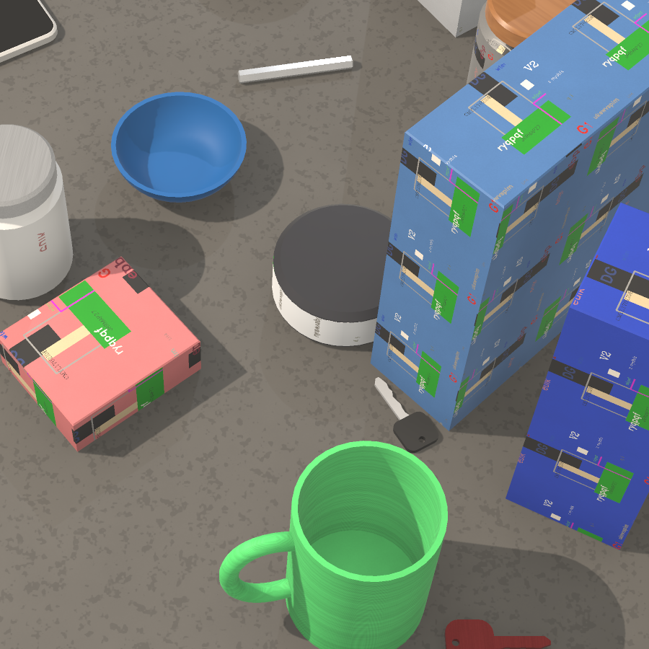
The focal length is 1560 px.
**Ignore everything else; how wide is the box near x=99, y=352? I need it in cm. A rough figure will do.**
Approximately 9 cm

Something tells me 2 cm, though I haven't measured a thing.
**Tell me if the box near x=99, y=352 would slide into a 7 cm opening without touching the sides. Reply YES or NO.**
NO

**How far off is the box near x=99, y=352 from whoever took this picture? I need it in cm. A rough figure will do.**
Approximately 88 cm

